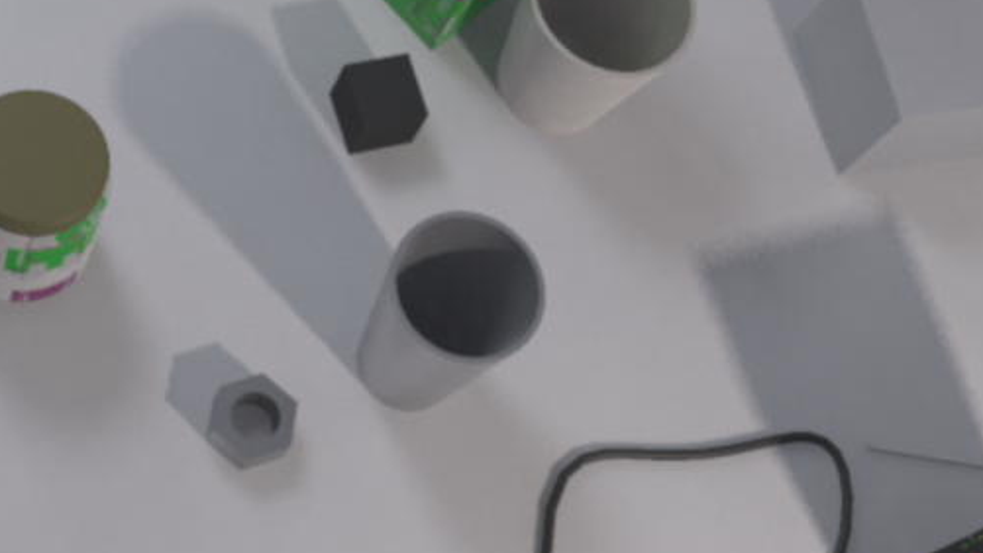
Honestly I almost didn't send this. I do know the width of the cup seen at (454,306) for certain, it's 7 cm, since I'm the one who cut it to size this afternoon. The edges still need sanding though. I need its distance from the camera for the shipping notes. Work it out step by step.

Physical size = 7.0 cm (given)
Opposite edges: (399, 243), (482, 371)
Size in the image = √((482 - 399)² + (371 - 243)²) = 153 px
Focal length ≈ 2130 px
Depth = focal length · physical size / size in the image = 2130 · 7.0 / 153 = 97.5 cm
